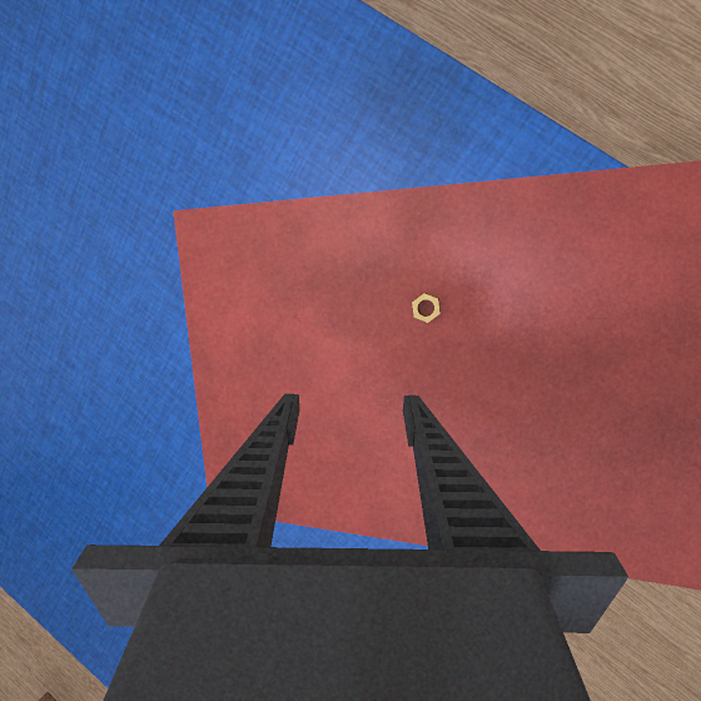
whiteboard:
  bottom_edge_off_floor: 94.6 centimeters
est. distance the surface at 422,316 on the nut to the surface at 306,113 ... 23.6 centimeters
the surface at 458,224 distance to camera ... 37.3 centimeters
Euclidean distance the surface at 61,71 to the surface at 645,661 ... 180.1 centimeters
